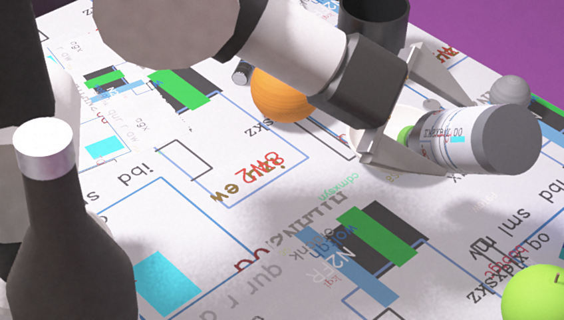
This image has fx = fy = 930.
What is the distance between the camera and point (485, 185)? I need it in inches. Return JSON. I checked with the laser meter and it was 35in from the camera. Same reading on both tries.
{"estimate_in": 35}
